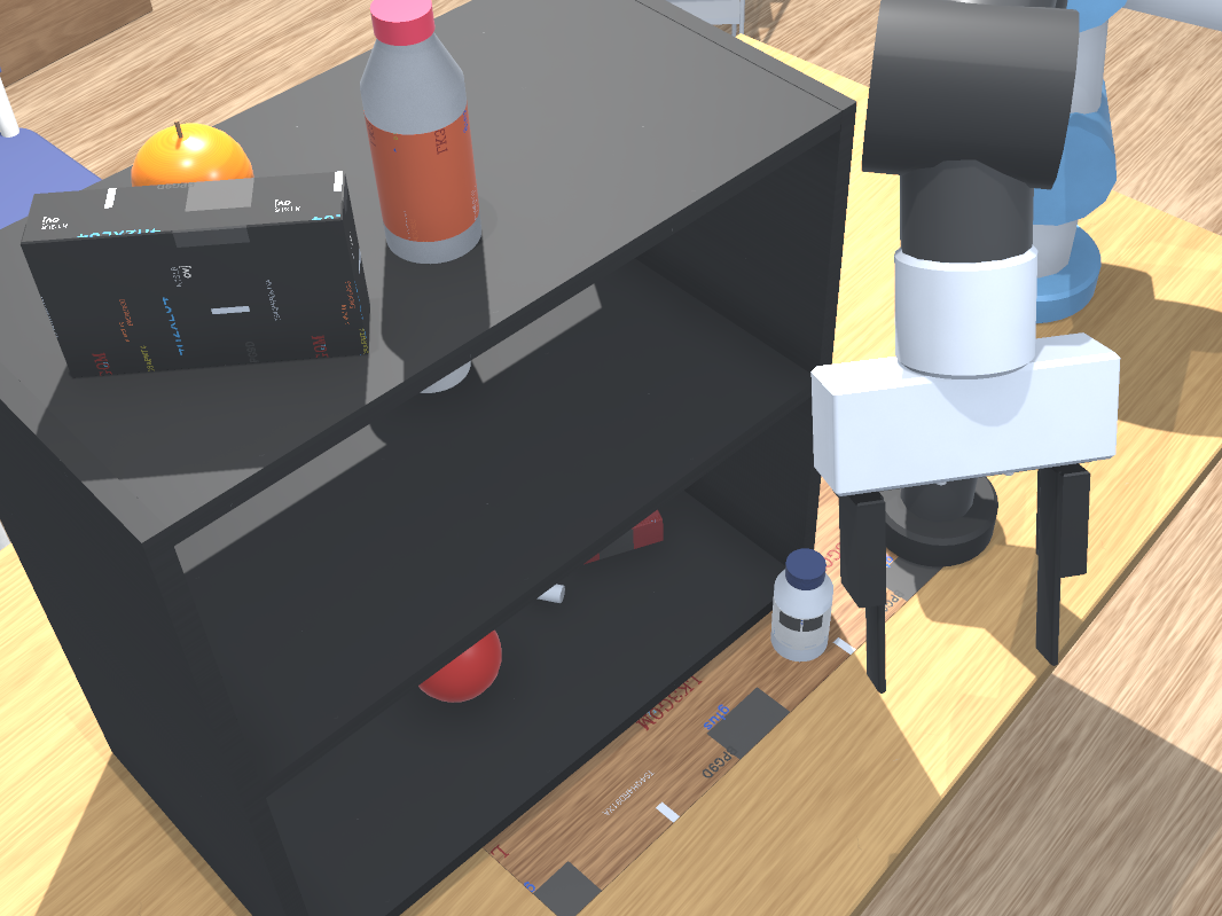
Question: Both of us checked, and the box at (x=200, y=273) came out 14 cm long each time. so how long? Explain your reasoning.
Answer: Physical size = 14.0 cm (from the question)
Answer: 14.0 cm
